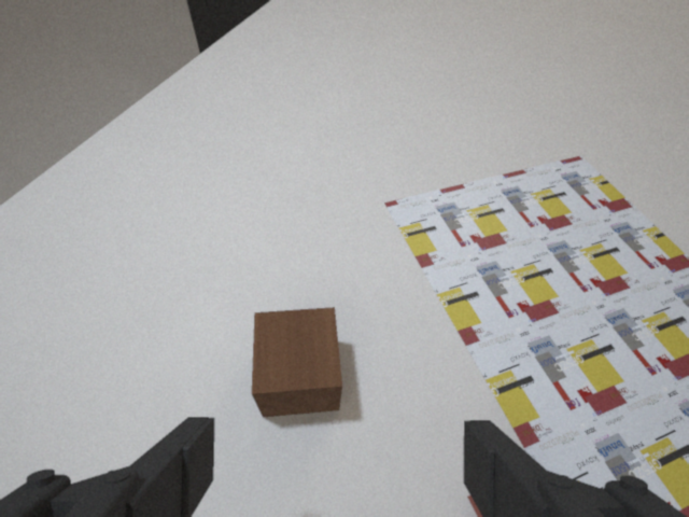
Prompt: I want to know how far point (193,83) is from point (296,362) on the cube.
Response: The straight-line distance between point (296,362) on the cube and point (193,83) is 35.9 cm.

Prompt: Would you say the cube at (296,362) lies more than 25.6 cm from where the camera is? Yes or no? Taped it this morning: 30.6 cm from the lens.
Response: Yes.

